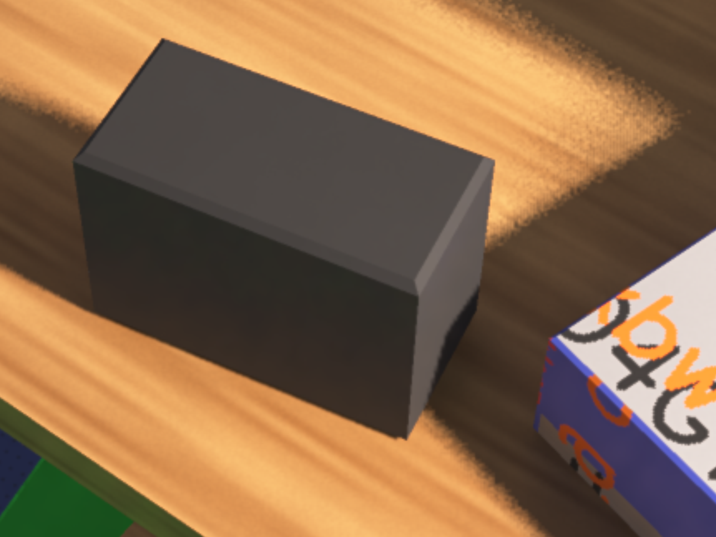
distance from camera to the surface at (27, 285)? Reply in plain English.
Looks like 33.9 centimetres.
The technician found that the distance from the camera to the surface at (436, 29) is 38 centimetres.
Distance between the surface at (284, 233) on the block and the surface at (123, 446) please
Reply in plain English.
I get 5.2 centimetres.
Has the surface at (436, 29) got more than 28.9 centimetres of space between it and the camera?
yes
